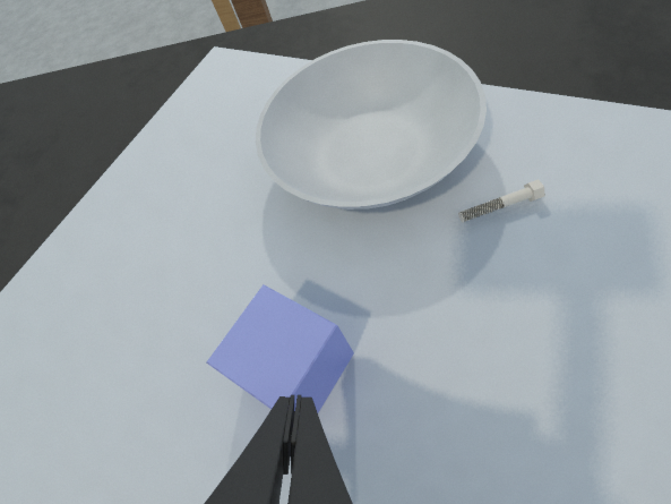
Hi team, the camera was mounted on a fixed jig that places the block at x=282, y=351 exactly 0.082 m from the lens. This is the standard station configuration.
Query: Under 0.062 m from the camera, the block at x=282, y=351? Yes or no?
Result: no
